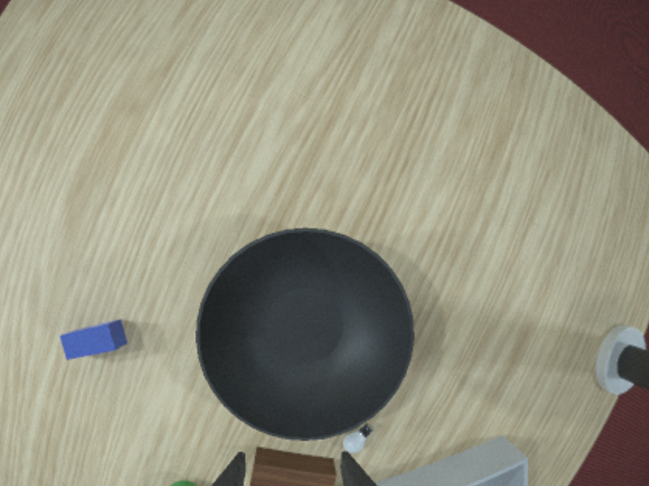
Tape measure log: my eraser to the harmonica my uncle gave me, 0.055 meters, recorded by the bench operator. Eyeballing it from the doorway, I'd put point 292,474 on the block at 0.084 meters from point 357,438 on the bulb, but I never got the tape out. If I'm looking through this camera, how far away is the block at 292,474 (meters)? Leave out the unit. 0.315
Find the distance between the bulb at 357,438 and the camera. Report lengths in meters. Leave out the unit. 0.339
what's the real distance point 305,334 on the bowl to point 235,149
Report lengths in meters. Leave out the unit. 0.19
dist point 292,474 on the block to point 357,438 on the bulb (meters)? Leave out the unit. 0.074
